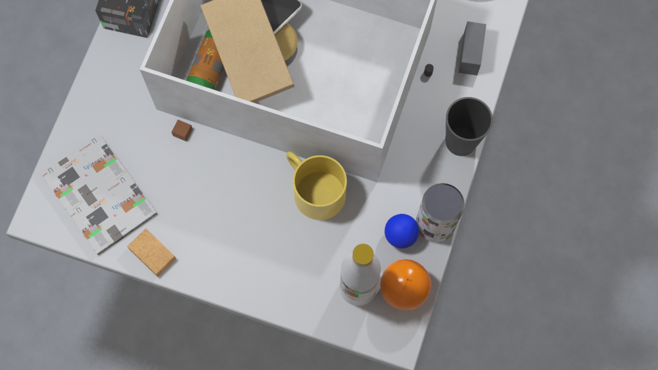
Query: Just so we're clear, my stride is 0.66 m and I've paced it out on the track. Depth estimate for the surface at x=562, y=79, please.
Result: approx. 2.64 m
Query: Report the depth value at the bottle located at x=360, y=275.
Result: approx. 1.51 m
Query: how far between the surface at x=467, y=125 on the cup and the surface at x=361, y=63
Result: approx. 0.21 m
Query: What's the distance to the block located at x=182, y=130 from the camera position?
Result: approx. 1.74 m
